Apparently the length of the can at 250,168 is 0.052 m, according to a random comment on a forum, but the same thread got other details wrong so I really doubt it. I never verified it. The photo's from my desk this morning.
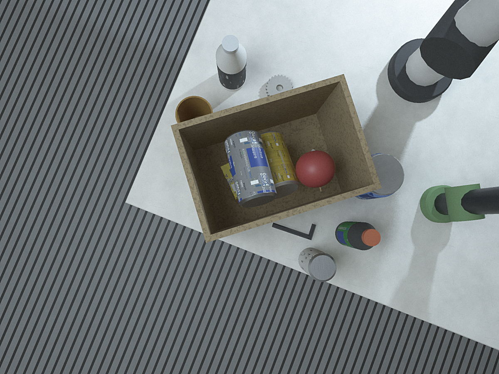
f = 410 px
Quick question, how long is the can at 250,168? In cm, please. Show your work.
Depth ≈ 69.0 cm
Edge pixels: (240, 130), (259, 205)
Apparent size = √((259 - 240)² + (205 - 130)²) = 77 px
Physical size = depth · apparent size / focal length = 69.0 · 77 / 410 = 13.0 cm
